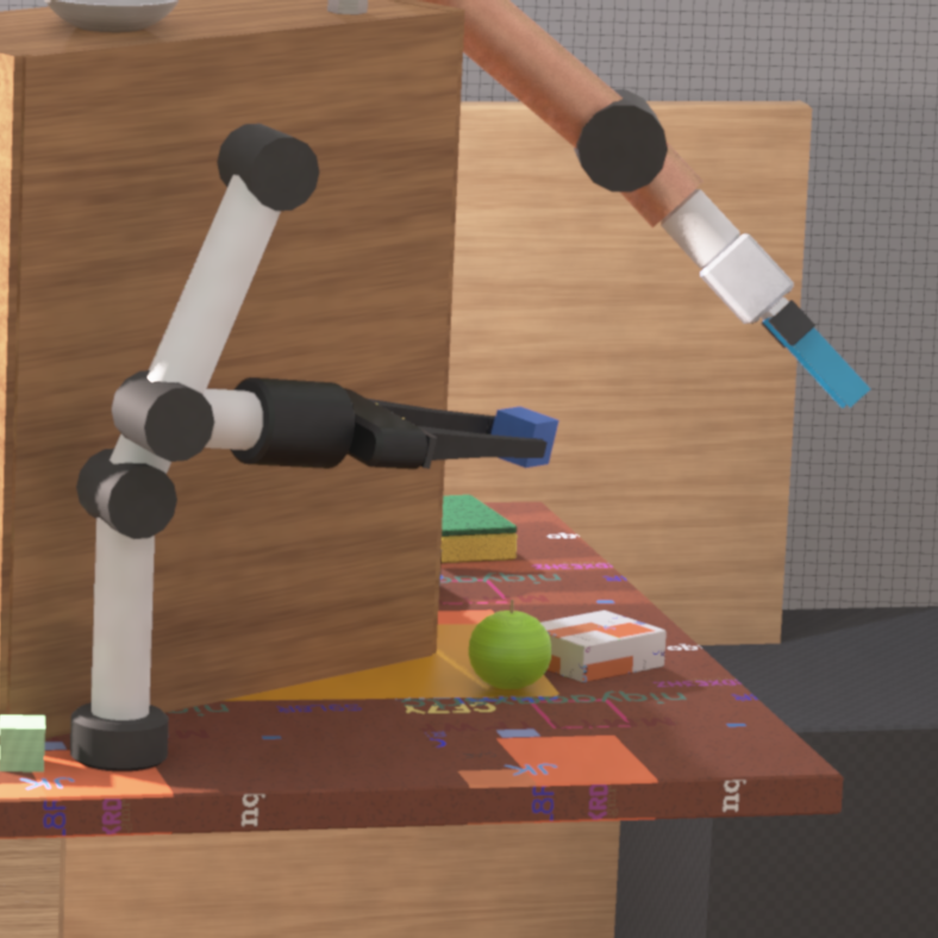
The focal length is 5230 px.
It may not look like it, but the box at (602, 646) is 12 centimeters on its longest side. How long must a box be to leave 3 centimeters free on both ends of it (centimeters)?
18 centimeters

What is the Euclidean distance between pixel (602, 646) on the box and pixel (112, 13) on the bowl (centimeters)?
Approximately 81 centimeters

